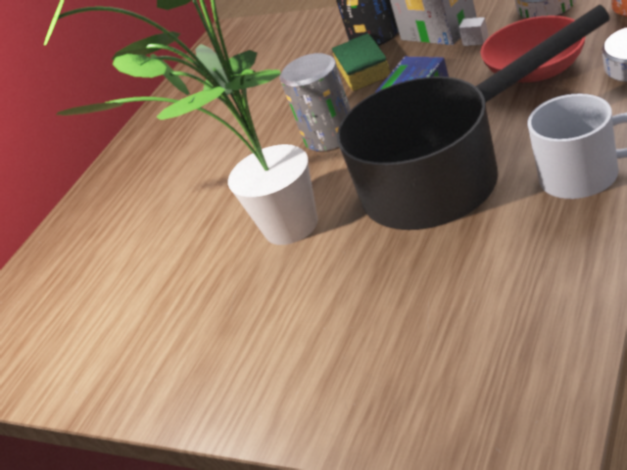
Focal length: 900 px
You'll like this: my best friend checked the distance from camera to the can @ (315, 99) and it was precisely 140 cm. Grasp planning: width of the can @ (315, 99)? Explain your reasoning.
Distance = 140.0 cm (as stated)
Endpoints: (293, 112), (344, 93)
Apparent size = √((344 - 293)² + (112 - 93)²) = 54 px
Real size = distance × apparent size / focal length = 140.0 × 54 / 900 = 8.4 cm
